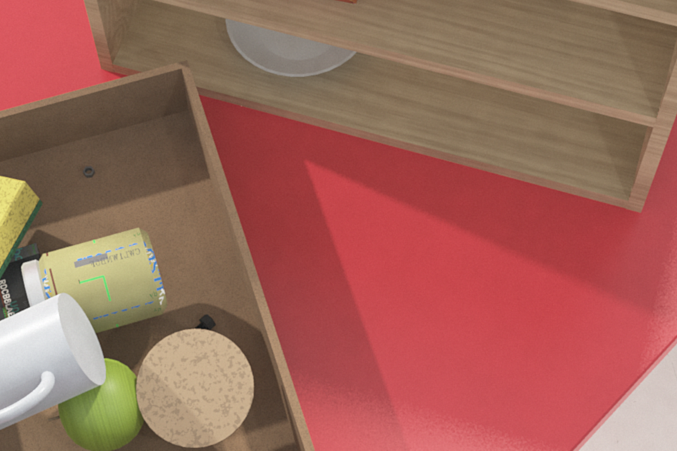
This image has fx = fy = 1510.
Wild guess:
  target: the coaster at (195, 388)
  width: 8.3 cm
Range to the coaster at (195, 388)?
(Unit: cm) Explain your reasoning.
Physical span: about 9.6 cm
Edge pixels: (142, 414), (247, 362)
Span in pixels = sqrt((247 - 142)^2 + (414 - 362)^2) = 117 px
Depth = focal length * physical span / span in pixels = 1510 * 9.6 / 117 = 123.9 cm
